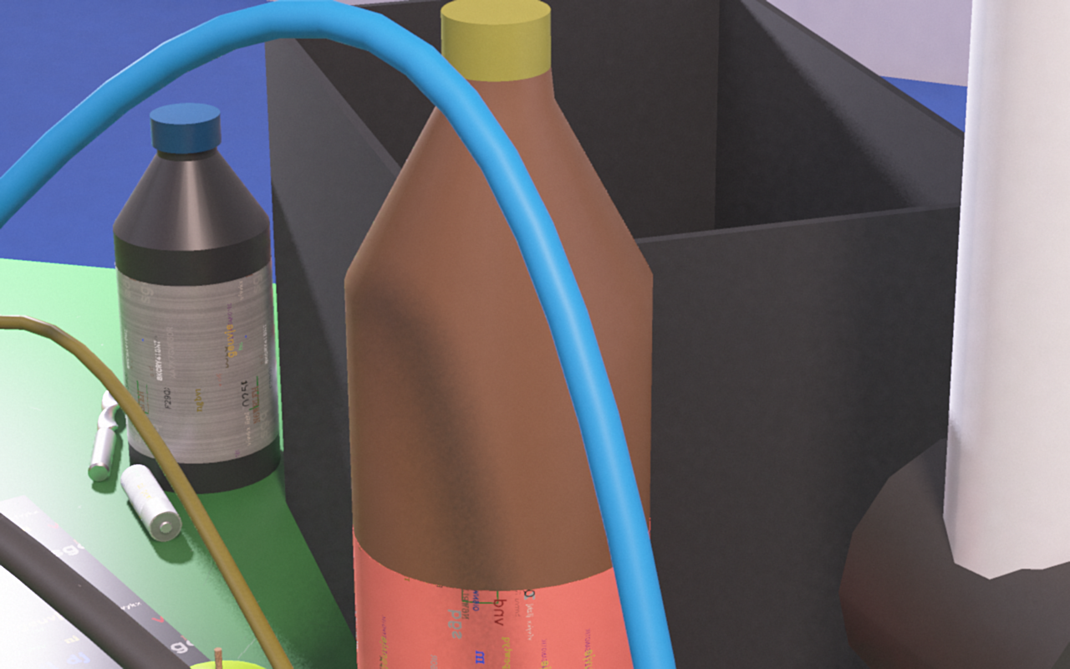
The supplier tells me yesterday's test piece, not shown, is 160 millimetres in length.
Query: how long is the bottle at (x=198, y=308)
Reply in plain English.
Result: around 171 millimetres
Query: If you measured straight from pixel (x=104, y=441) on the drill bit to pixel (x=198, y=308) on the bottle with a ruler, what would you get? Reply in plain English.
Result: Around 99 millimetres, point to point.
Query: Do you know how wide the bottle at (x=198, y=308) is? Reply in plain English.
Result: Something like 67 millimetres.
